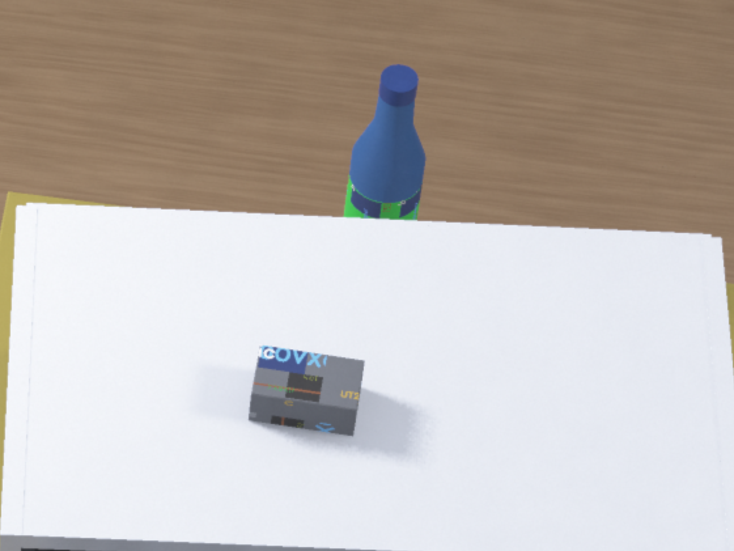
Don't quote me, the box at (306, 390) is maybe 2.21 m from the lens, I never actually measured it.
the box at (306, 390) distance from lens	2.98 m
